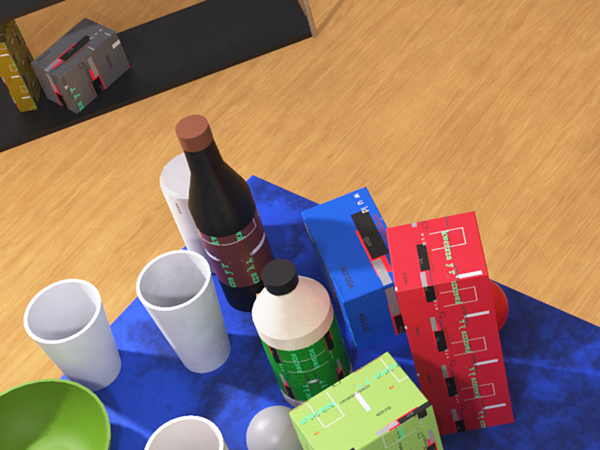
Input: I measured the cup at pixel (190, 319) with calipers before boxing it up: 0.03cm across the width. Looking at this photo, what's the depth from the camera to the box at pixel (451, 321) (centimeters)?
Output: It's roughly 104cm from the lens.
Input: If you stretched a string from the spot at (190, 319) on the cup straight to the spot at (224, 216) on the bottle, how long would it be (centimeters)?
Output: My estimate is 10cm.
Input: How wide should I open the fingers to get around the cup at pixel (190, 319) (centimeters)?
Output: It looks closer to 6.3cm, so I'd double-check that 0.03cm.
